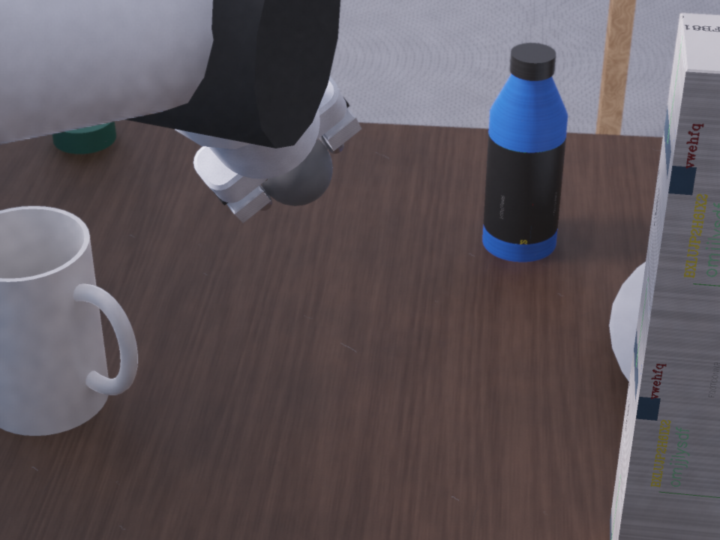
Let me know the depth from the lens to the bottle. 962 mm or so.
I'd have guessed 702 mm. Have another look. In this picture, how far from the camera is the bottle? 962 mm or so.
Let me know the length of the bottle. Looks like 155 mm.
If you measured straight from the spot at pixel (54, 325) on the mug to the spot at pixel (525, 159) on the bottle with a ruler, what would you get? 336 mm
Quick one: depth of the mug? That's 821 mm.
